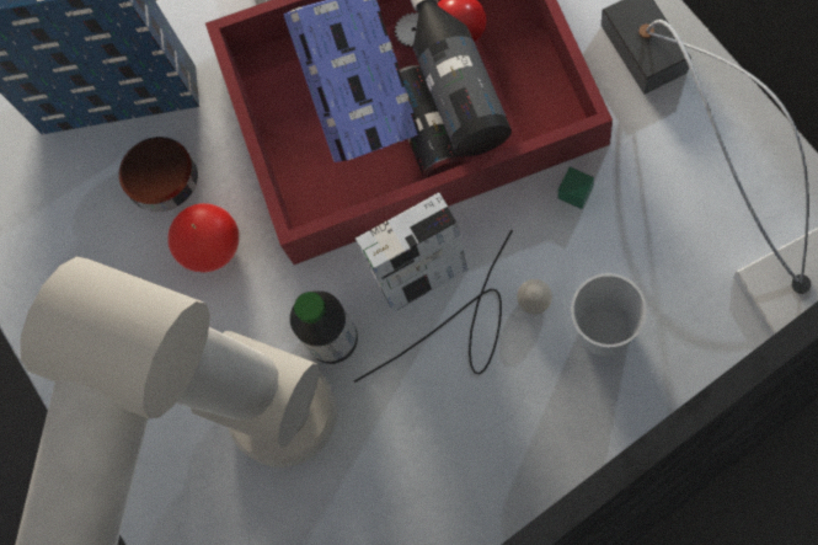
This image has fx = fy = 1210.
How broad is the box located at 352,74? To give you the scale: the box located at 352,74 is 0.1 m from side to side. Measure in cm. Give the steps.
True size ≈ 10.0 cm (as stated)
Answer: 10.0 cm
